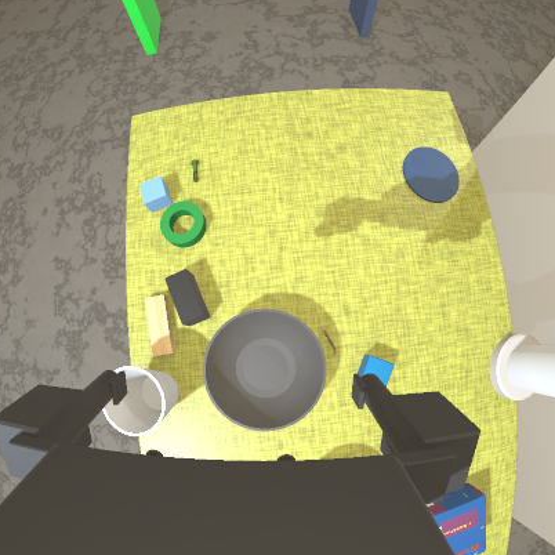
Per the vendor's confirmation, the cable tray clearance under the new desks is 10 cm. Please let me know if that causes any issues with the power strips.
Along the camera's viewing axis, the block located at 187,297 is 38 cm out.
